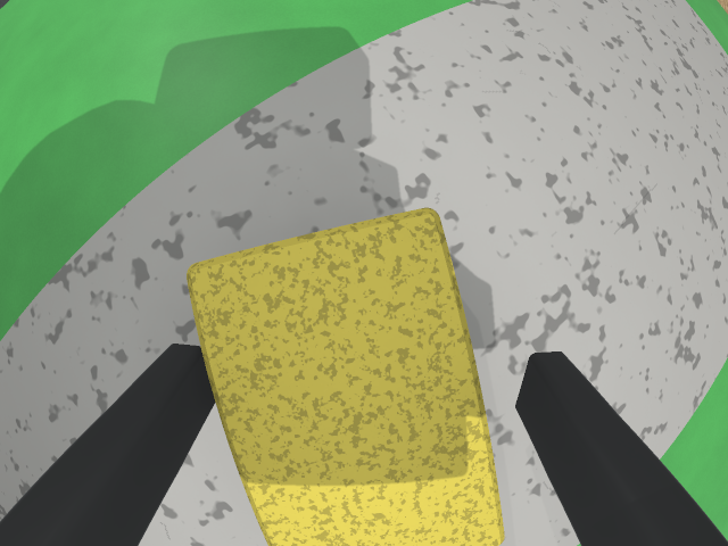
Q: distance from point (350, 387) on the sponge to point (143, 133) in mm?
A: 110
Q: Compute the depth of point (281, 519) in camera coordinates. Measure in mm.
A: 69
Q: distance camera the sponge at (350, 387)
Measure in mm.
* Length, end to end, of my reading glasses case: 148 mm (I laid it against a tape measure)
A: 73
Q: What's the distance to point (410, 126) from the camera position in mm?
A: 110
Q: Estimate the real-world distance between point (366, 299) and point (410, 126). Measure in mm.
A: 65
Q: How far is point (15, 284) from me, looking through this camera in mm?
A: 97
